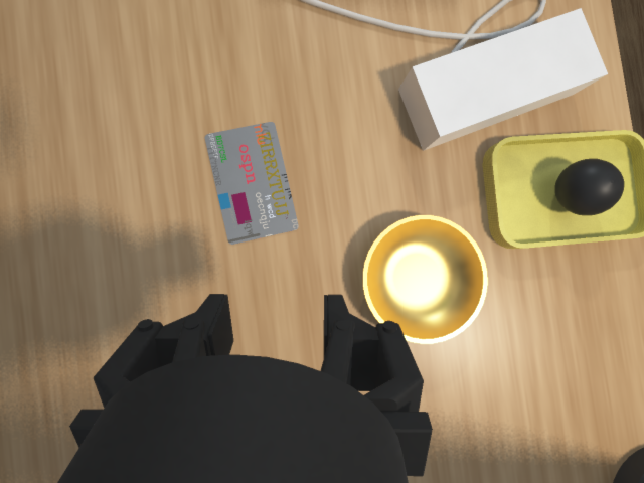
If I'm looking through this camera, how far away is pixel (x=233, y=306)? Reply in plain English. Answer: Maybe 0.282 metres.
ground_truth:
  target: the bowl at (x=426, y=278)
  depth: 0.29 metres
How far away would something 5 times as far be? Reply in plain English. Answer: That comes to 1.45 metres.
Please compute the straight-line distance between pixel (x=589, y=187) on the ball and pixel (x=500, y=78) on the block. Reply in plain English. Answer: I get 0.099 metres.
